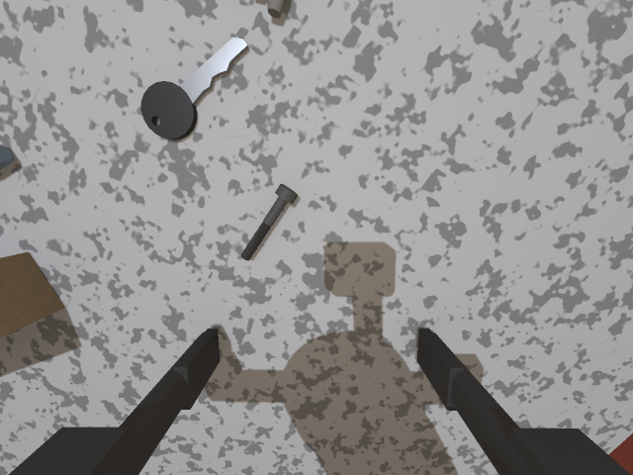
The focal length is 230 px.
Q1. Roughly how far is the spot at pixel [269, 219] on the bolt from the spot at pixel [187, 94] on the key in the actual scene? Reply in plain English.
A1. A straight line from the spot at pixel [269, 219] on the bolt to the spot at pixel [187, 94] on the key would be 63 millimeters long.

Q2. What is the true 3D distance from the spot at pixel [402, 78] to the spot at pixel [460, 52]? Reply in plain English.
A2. The vector from the spot at pixel [402, 78] to the spot at pixel [460, 52] has a length of 25 millimeters.

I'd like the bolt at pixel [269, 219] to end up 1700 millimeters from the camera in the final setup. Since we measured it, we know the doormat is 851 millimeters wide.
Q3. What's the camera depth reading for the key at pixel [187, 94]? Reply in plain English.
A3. In camera coordinates, the key at pixel [187, 94] has a depth of 101 millimeters.

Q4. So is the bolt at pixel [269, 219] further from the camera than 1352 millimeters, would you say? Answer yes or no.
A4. No

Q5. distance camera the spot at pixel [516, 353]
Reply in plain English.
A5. The range from the camera to the spot at pixel [516, 353] is 126 millimeters.

